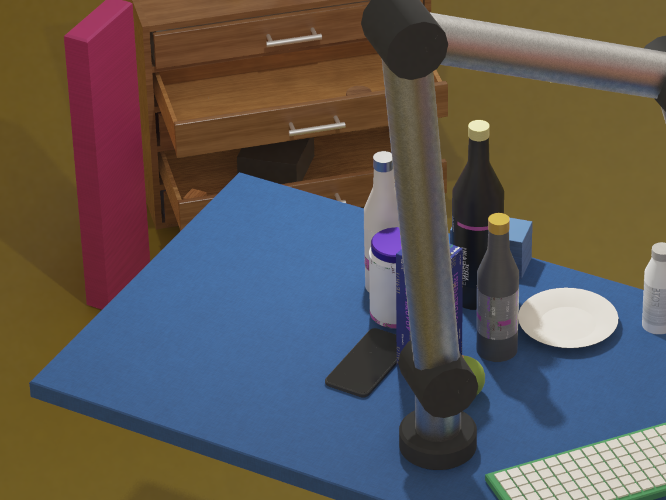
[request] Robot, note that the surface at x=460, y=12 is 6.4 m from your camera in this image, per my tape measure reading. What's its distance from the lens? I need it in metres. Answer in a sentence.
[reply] It's 6.4 m.
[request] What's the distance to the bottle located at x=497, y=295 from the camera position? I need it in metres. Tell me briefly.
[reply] 4.18 m from the camera.
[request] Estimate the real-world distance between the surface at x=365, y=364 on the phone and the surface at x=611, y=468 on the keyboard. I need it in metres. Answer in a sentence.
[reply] It comes to 0.42 m.
